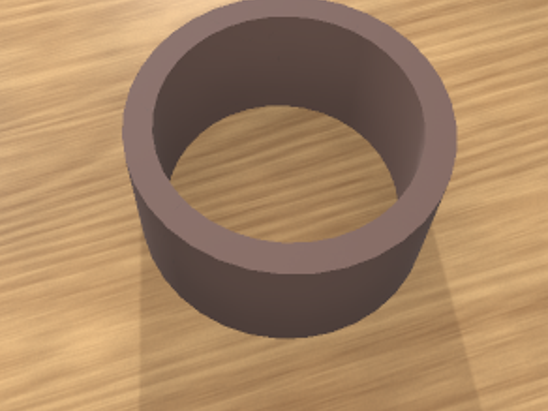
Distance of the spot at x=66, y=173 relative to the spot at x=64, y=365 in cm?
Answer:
Approximately 6.6 cm.
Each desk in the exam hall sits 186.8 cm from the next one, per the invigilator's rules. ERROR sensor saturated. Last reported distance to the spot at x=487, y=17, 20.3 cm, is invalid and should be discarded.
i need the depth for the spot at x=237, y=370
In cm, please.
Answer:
Approximately 24 cm.
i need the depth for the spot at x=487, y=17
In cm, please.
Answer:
Approximately 30.5 cm.
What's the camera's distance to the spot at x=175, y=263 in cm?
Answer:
Approximately 22.6 cm.
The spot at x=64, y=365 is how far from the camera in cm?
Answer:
Approximately 23.8 cm.
